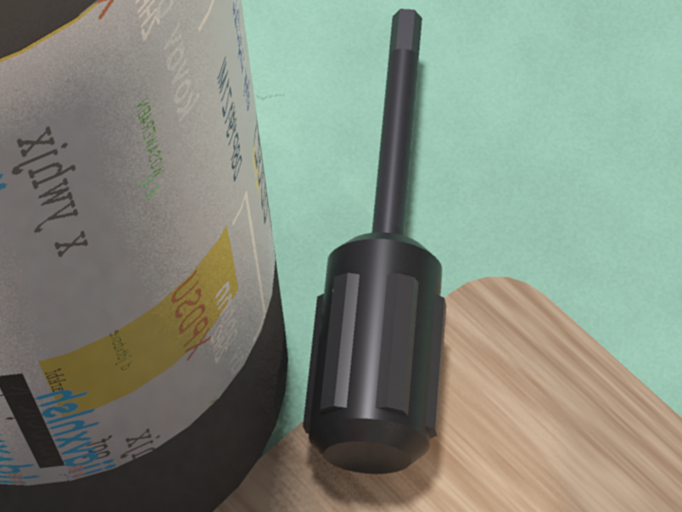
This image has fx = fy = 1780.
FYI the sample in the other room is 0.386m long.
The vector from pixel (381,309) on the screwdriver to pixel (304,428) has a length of 0.025m.
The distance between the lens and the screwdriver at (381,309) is 0.31m.
